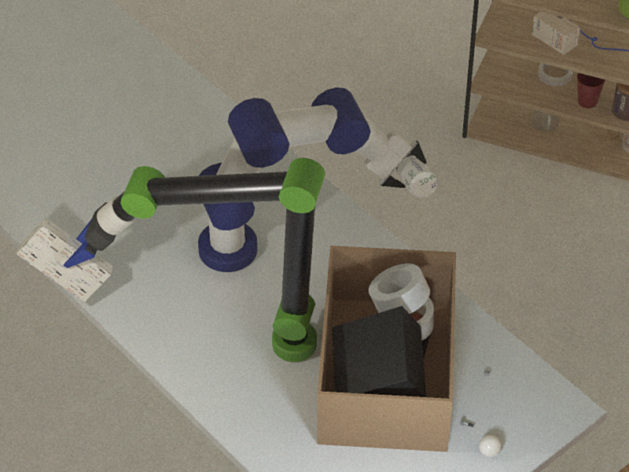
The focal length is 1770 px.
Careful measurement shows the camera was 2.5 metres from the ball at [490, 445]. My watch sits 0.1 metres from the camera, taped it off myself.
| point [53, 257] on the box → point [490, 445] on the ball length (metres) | 0.7 |
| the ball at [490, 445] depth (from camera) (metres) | 2.5 |
